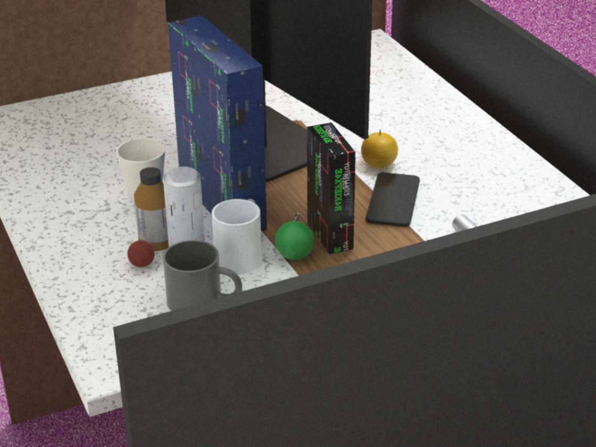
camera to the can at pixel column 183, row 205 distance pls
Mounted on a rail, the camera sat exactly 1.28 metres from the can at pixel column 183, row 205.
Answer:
1.28 metres
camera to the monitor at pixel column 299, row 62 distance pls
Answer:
1.4 metres
